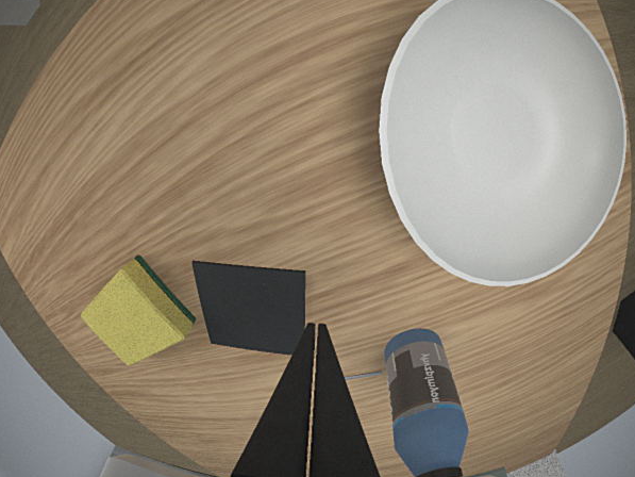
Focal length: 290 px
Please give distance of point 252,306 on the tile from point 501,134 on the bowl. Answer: 20.7 cm
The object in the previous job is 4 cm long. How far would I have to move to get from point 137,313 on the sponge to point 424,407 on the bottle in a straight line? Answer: 22 cm
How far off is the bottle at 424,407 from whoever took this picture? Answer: 14.5 cm
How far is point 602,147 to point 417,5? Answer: 14 cm
